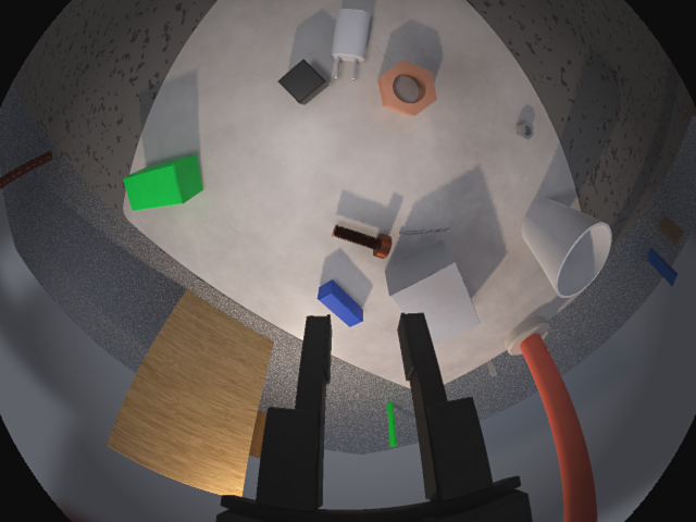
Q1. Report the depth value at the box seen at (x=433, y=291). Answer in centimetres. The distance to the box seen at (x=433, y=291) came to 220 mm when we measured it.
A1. 22 centimetres

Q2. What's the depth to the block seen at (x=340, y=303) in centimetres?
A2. 25.5 centimetres

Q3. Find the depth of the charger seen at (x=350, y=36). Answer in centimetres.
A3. 11.4 centimetres

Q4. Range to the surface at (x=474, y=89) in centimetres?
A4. 14.6 centimetres

